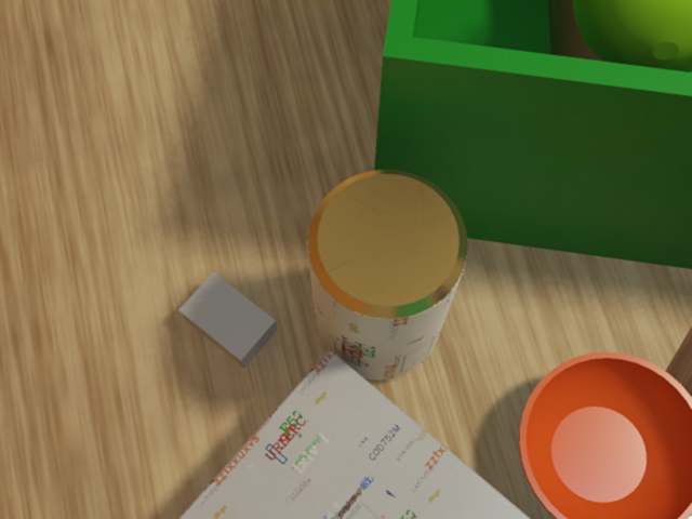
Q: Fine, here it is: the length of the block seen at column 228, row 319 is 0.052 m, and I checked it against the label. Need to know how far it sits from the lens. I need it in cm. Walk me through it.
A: Physical span ≈ 5.2 cm (your figure)
Endpoints: (195, 292), (262, 346)
Span in the image = √((262 − 195)² + (346 − 292)²) = 86 px
Focal length ≈ 910 px
Depth = focal length × physical span ÷ span in the image = 910 × 5.2 ÷ 86 = 55.0 cm
